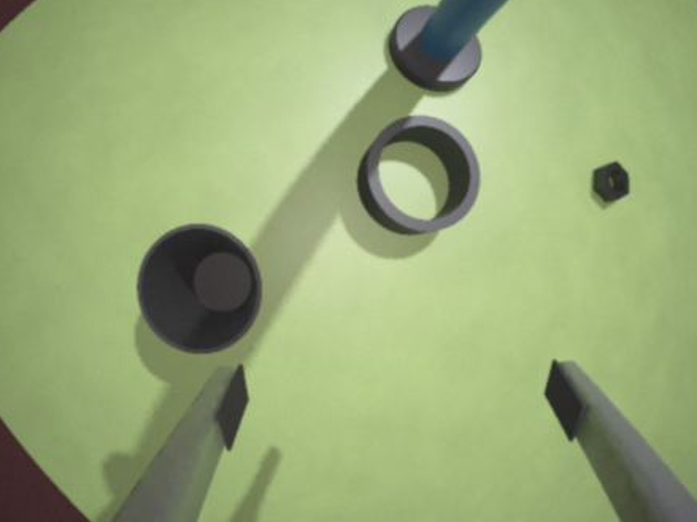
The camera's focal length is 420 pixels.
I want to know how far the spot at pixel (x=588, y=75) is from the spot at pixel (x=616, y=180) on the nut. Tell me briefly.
The distance is about 12.7 centimeters.
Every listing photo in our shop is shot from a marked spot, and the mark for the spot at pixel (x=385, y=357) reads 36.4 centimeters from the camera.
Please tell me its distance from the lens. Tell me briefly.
It's 36.4 centimeters, as stated.
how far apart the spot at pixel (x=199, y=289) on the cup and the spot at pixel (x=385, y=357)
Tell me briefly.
Straight line: 17 centimeters.
